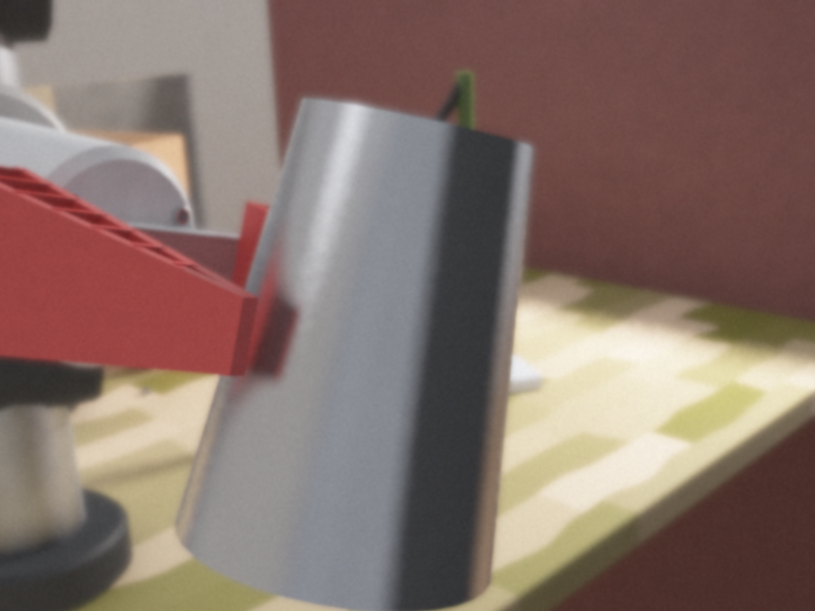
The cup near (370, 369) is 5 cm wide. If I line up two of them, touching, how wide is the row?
10 cm
